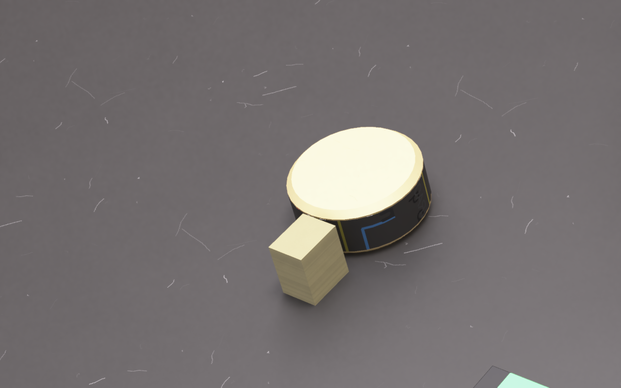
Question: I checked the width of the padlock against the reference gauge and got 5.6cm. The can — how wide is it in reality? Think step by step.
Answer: Depth ≈ 118.7 cm
Edge pixels: (291, 207), (426, 173)
Apparent span = √((426 - 291)² + (207 - 173)²) = 139 px
Focal length ≈ 1970 px
Actual span = depth · apparent span / focal length = 118.7 · 139 / 1970 = 8.4 cm
